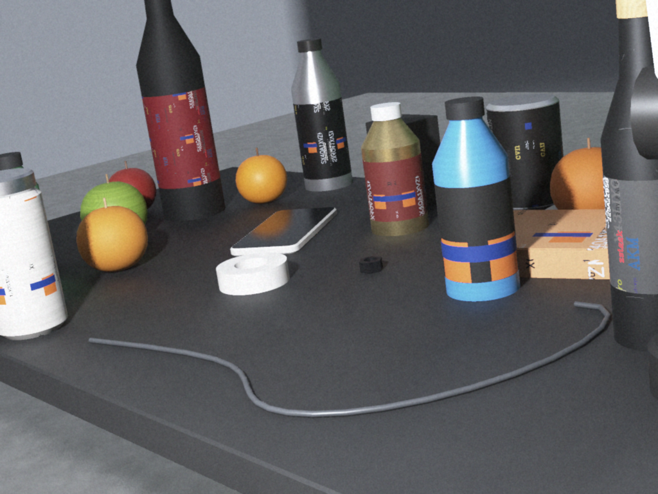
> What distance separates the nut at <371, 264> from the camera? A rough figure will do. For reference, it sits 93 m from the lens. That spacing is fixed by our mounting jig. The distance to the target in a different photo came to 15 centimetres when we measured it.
That 93 m doesn't fit this picture. I'd estimate 93 centimetres.
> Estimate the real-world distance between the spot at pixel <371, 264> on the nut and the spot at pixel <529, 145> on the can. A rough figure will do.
approximately 23 centimetres
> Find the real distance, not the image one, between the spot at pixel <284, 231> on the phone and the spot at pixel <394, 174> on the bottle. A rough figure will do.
approximately 14 centimetres
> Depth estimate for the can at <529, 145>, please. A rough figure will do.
approximately 104 centimetres
